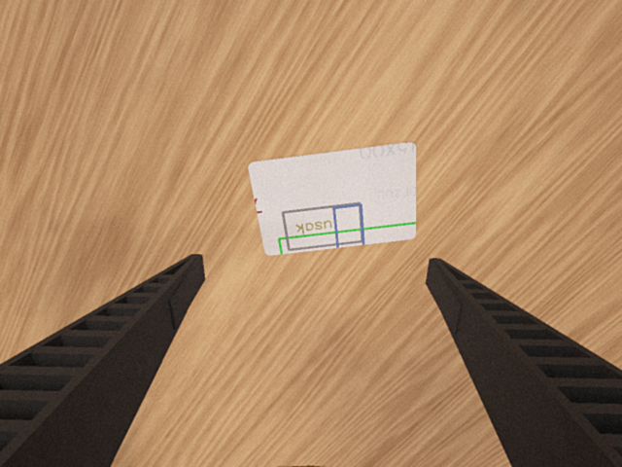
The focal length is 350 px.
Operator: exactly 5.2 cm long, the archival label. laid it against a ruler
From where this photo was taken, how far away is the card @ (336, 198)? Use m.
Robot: 0.187 metres
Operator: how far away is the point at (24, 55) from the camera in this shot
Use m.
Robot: 0.158 metres
